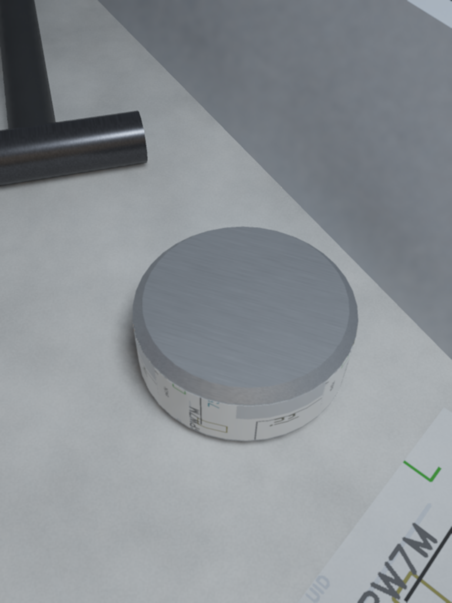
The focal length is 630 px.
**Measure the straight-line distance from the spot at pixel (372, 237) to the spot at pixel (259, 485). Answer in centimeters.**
Taking depth into account, the spot at pixel (372, 237) and the spot at pixel (259, 485) are 11.8cm apart.

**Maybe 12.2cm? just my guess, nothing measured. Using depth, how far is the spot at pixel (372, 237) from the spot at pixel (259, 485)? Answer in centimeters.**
Straight-line distance, the spot at pixel (372, 237) to the spot at pixel (259, 485): 11.8cm.

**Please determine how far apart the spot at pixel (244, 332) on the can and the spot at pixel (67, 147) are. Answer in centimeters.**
In the real scene, the spot at pixel (244, 332) on the can and the spot at pixel (67, 147) are separated by 14.9cm, point to point.

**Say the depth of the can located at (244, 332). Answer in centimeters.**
The camera sees the can located at (244, 332) at a depth of 22.7cm.

